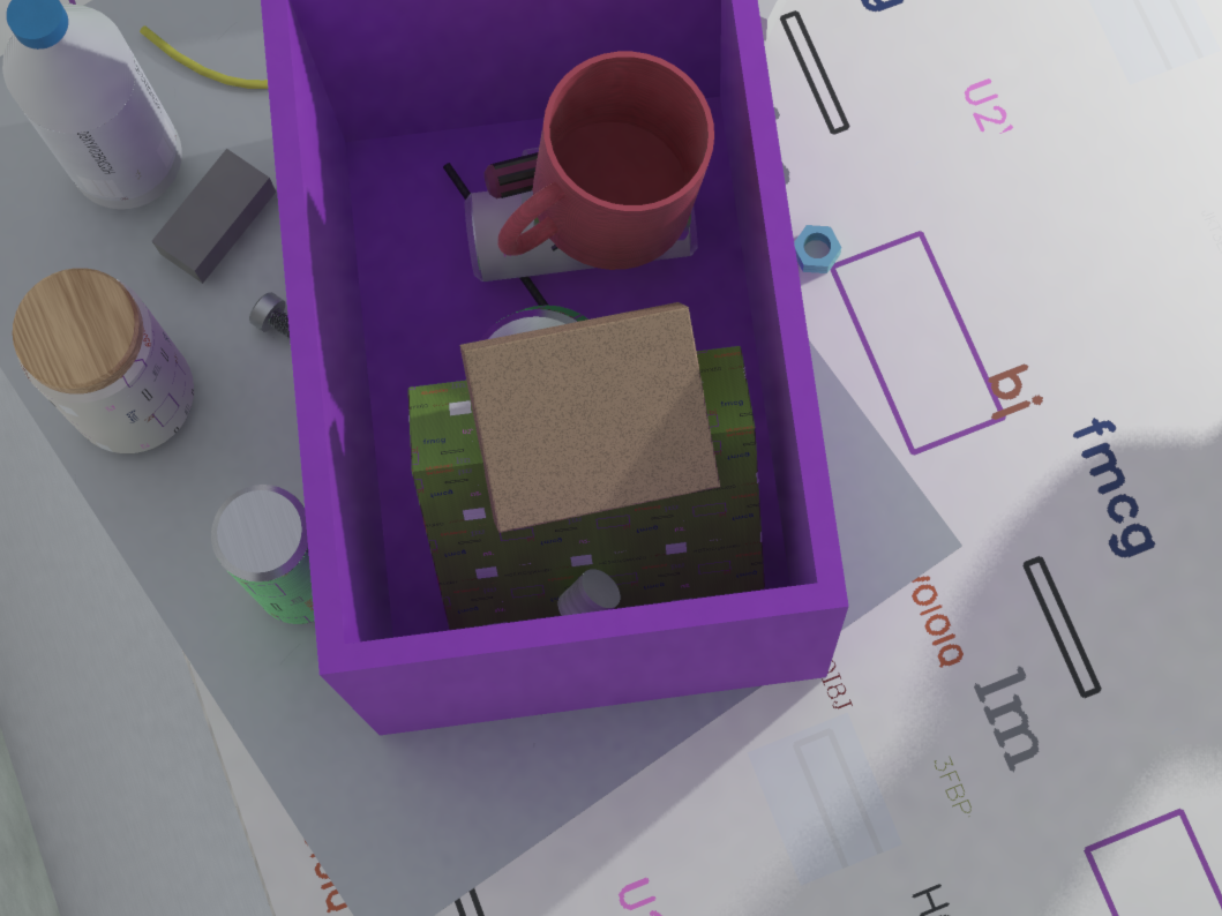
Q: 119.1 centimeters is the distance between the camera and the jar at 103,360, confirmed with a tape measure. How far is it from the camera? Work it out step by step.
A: Distance from the camera ≈ 119.1 cm (from the question)
No estimate is needed, so the answer is 119.1 cm.
